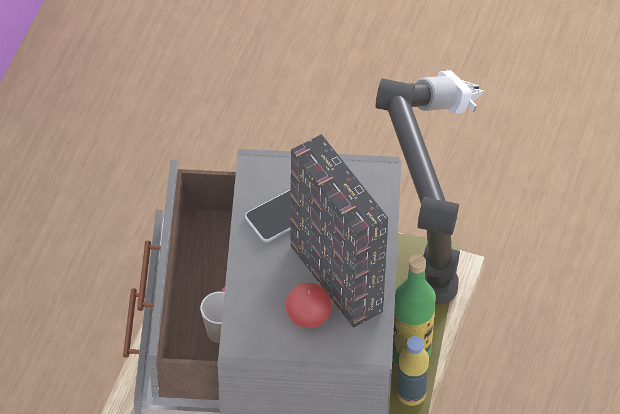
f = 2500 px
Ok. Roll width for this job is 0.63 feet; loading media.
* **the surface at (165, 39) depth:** 20 feet
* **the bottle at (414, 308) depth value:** 15 feet
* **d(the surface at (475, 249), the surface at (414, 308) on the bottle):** 4 feet
